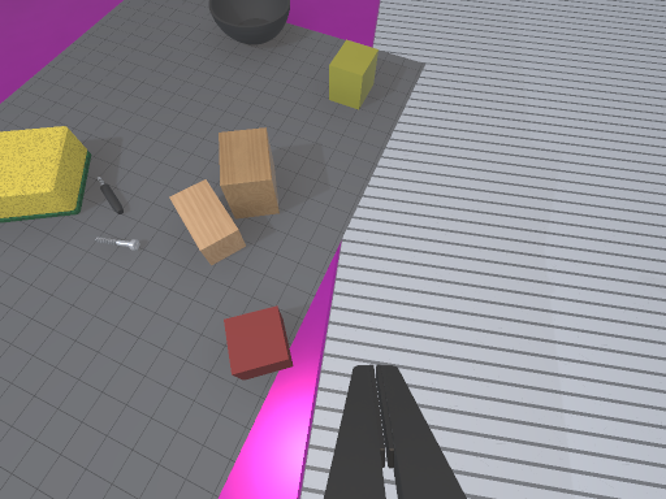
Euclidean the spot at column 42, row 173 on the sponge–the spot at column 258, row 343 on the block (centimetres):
24
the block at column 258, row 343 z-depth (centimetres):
24
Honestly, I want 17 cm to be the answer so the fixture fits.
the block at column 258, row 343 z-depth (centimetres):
24
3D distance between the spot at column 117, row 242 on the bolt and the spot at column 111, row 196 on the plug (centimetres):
5
